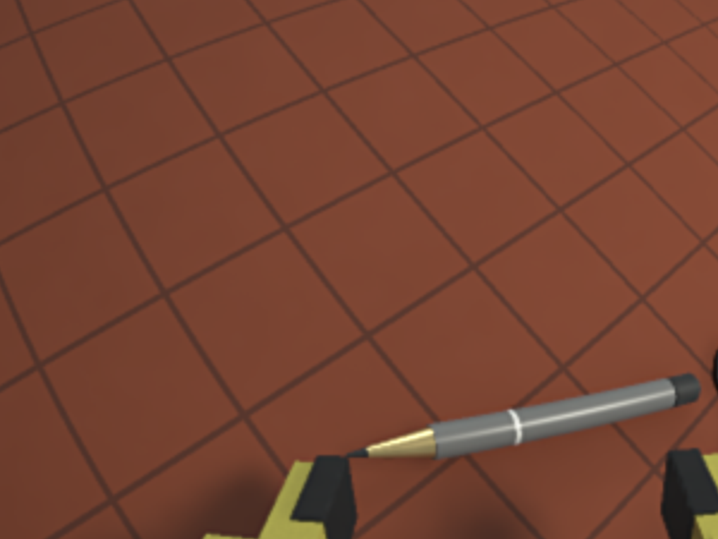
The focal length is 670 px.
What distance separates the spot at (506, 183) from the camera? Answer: 241 millimetres
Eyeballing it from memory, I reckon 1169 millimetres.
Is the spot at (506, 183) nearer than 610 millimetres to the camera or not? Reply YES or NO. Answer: YES
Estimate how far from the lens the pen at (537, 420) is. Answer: 185 millimetres
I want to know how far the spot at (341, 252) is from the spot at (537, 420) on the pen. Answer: 81 millimetres
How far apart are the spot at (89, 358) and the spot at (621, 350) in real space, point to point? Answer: 170 millimetres
